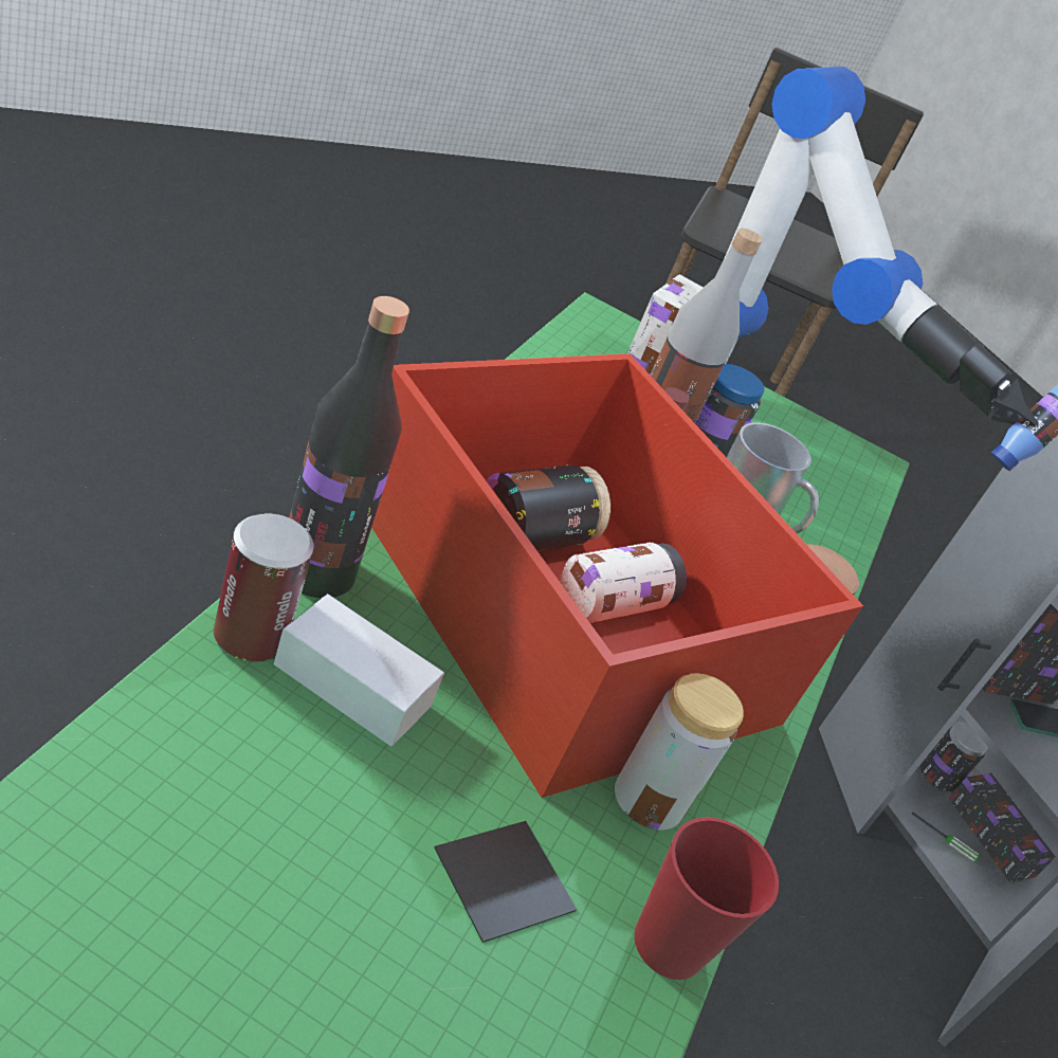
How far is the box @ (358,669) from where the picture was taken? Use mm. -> 1023
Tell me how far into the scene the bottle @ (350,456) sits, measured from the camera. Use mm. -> 1035
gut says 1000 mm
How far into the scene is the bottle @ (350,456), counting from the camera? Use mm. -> 1035
